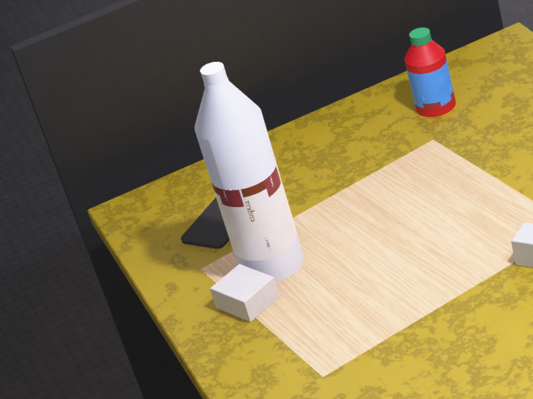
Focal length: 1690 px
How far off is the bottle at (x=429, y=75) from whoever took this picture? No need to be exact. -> 244 cm
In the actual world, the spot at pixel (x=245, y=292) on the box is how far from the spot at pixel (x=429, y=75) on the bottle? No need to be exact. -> 47 cm
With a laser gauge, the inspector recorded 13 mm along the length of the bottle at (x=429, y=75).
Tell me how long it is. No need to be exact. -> That 13 mm doesn't fit this picture. I'd estimate 13 cm.
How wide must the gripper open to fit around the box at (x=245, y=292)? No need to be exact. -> 7 cm
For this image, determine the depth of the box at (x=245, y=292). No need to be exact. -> 217 cm
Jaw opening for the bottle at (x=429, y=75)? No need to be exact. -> 6 cm
